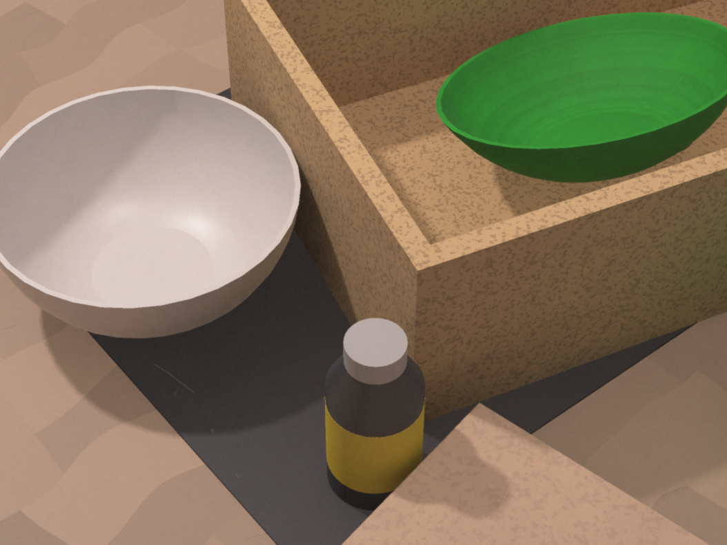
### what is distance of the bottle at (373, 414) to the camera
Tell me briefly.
About 0.732 metres from the camera.

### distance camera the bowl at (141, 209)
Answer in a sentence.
The depth is 0.923 metres.

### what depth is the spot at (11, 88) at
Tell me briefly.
Looks like 1.012 metres.

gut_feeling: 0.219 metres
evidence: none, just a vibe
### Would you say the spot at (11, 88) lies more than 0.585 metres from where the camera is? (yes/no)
yes

